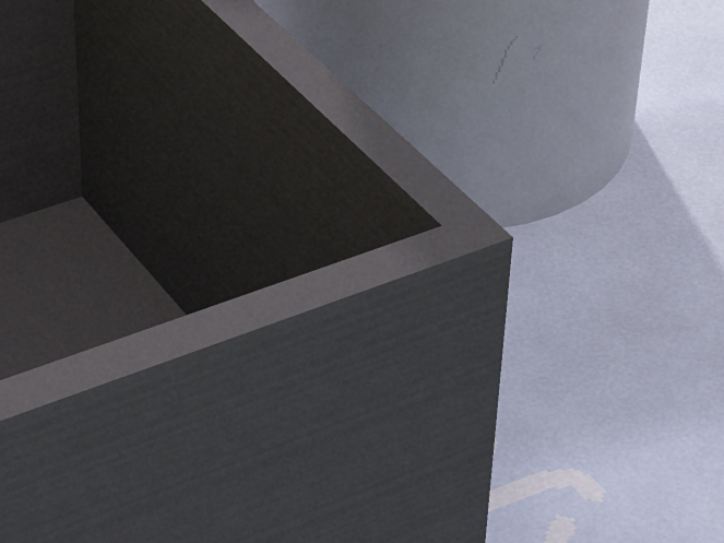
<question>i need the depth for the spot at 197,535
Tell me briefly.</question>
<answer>It's about 28.5 centimetres away.</answer>
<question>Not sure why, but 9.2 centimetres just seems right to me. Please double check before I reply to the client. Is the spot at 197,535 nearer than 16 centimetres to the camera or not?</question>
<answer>No.</answer>
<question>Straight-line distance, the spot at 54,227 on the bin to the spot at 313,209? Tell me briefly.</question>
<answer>About 8 centimetres, straight-line.</answer>
